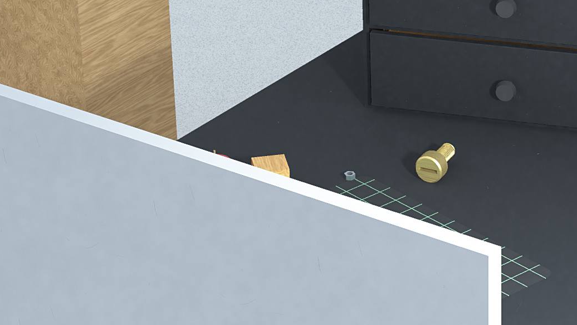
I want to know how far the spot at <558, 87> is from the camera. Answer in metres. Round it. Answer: 3.5 metres.
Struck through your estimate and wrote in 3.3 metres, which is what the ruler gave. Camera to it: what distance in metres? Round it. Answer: 3.3 metres.
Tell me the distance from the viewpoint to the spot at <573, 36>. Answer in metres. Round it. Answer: 3.3 metres.
